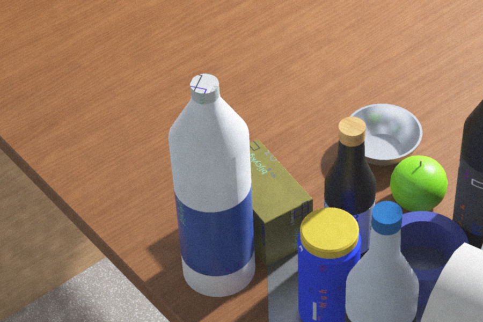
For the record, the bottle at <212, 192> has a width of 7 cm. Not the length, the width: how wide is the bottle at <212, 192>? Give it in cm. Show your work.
Physical size = 7.0 cm (given)
No estimate is needed, so the answer is 7.0 cm.
